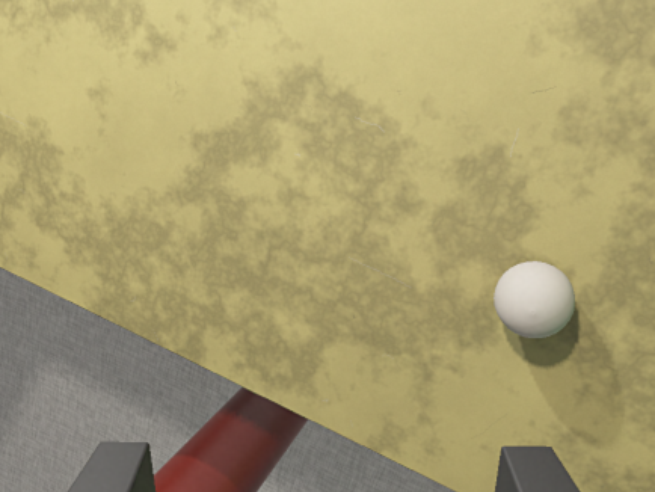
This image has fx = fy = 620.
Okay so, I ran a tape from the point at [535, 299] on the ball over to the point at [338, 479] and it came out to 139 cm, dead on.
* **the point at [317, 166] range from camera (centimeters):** 39
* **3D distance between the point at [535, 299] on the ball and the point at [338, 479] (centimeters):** 139
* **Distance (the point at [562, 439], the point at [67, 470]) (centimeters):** 190
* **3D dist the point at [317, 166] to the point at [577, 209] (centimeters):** 16
